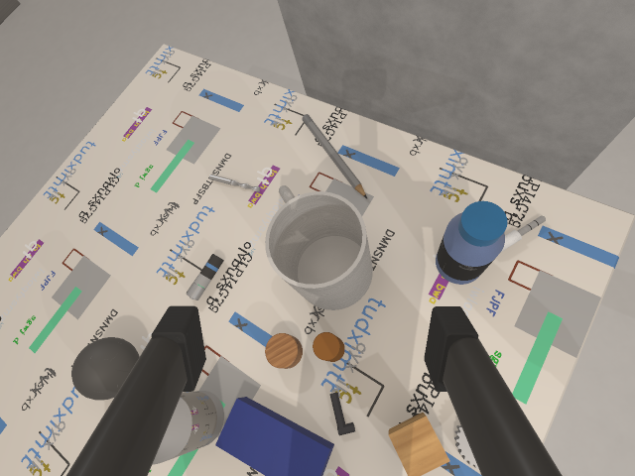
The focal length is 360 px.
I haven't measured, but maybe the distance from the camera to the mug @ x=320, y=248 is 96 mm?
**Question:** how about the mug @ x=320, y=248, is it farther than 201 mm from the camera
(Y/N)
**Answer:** Y

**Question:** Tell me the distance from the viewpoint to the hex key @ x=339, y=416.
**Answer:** roughly 311 mm

